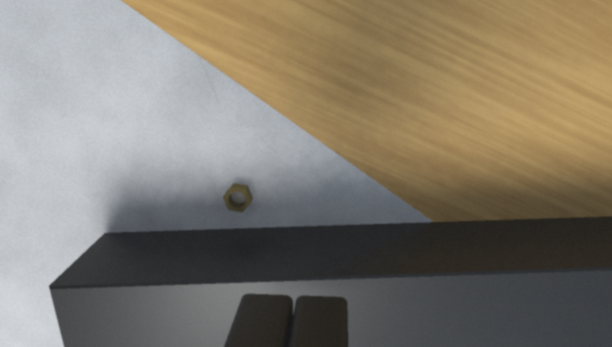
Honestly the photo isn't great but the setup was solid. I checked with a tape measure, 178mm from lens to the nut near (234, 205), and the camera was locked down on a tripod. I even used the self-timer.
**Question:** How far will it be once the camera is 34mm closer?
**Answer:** 144mm

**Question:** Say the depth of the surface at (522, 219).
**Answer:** 178mm

